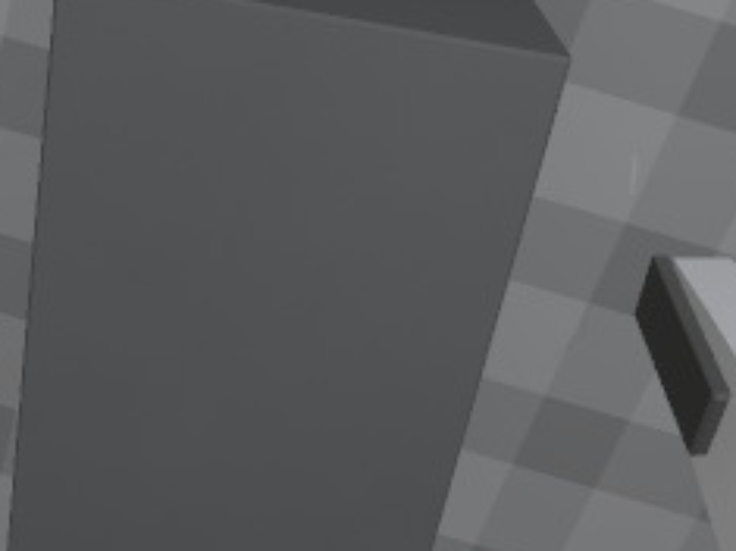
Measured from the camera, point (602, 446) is 11.9 in away.
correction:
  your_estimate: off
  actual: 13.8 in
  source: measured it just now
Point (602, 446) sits 13.8 in from the camera.
